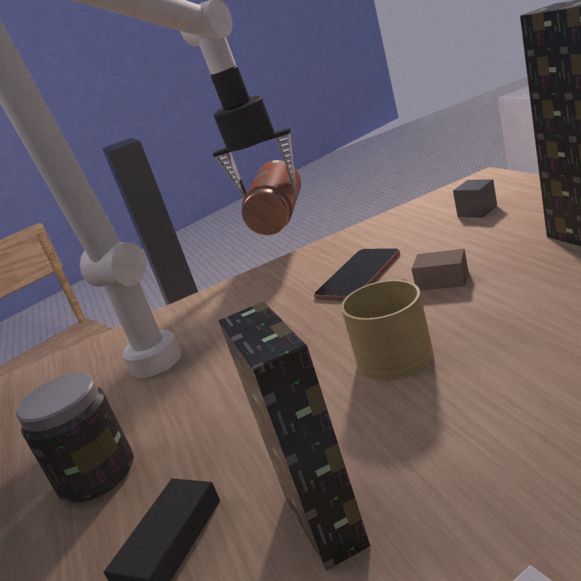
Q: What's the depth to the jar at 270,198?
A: 959 mm.
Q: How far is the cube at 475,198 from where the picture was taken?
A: 949 mm.
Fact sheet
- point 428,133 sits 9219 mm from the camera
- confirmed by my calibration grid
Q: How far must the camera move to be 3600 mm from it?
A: 5619 mm.
